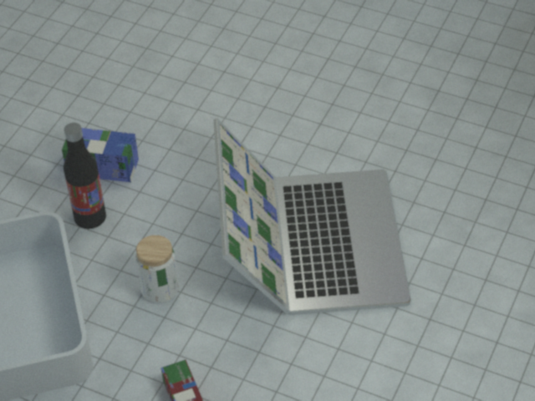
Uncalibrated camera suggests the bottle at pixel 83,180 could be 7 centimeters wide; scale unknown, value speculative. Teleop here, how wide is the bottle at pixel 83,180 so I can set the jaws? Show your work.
Depth ≈ 227.4 cm
Edges: (65, 179), (98, 172)
Apparent span = √((98 − 65)² + (179 − 172)²) = 34 px
Focal length ≈ 1290 px
True span = depth × apparent span ÷ focal length = 227.4 × 34 ÷ 1290 = 6.0 cm
